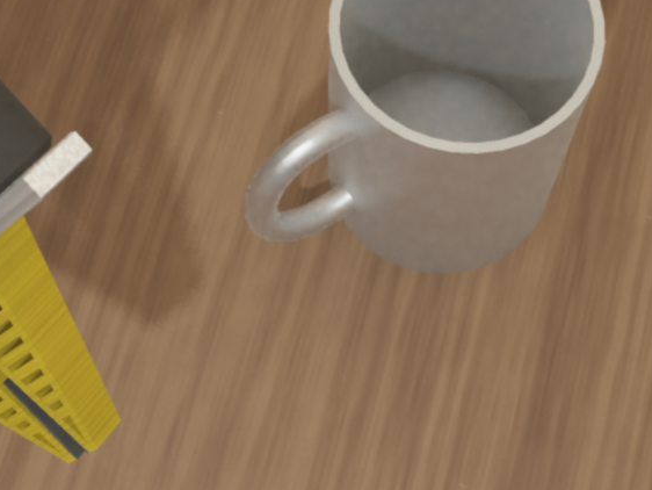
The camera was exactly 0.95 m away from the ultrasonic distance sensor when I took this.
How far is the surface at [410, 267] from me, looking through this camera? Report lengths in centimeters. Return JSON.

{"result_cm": 49}

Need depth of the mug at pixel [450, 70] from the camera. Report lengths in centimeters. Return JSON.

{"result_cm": 51.2}

